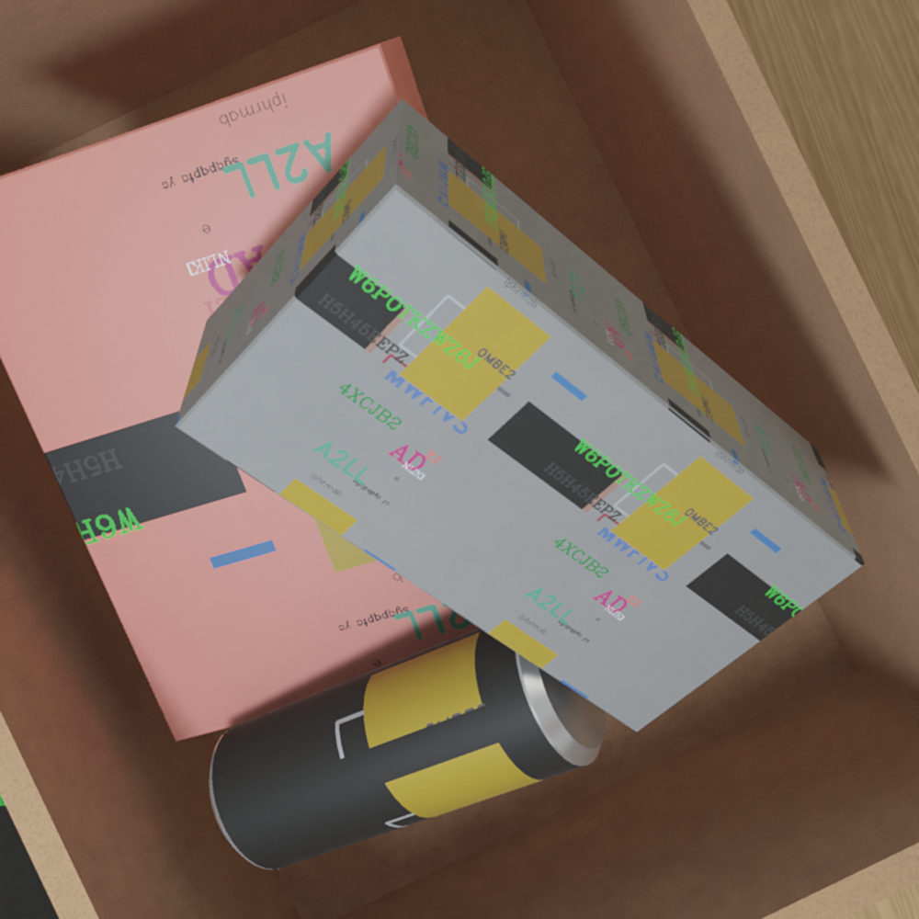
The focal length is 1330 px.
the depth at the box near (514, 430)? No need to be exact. Looks like 35 centimeters.
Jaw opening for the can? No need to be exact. About 5 centimeters.
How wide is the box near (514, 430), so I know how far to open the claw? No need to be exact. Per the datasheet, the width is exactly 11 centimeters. 11 centimeters
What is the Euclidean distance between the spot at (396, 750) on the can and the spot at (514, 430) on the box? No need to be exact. 13 centimeters
